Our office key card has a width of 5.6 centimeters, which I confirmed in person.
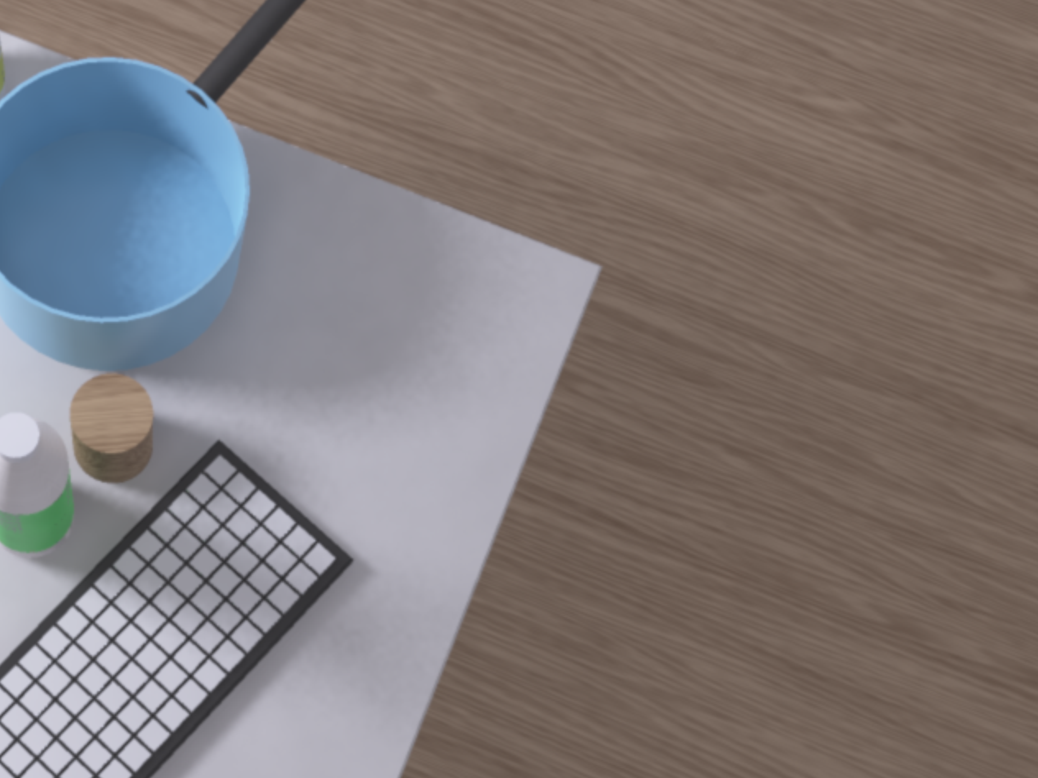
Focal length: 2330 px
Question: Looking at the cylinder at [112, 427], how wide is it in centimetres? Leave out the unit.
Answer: 6

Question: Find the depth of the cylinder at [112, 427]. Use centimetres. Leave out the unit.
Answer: 161

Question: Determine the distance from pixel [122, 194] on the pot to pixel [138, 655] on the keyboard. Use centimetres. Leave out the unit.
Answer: 35

